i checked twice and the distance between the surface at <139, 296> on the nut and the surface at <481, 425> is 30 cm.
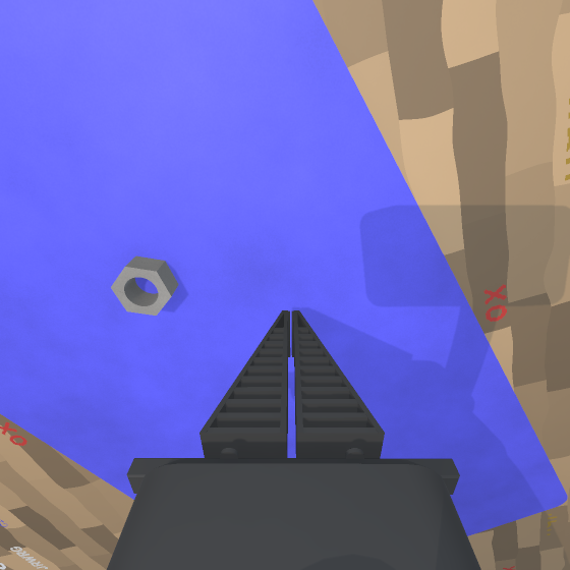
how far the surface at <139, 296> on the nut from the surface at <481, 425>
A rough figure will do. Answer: 30 cm
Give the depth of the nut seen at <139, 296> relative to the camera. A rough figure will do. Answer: 22 cm
